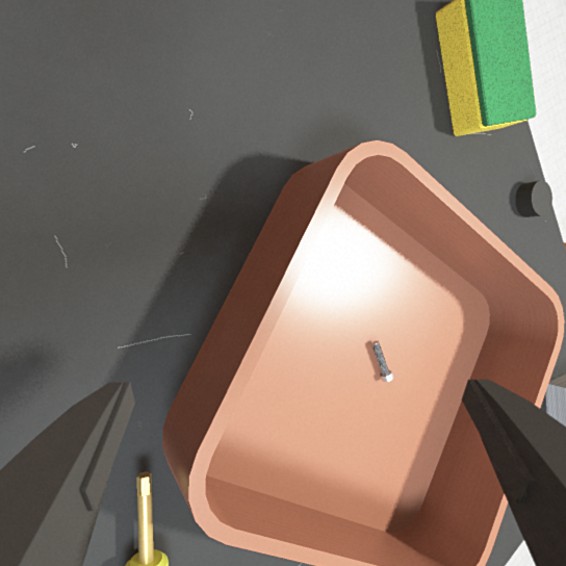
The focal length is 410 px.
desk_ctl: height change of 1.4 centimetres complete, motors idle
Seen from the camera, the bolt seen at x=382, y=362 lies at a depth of 30.5 centimetres.
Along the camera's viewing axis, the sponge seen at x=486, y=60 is 30.8 centimetres out.
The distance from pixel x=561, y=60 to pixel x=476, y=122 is 177 centimetres.
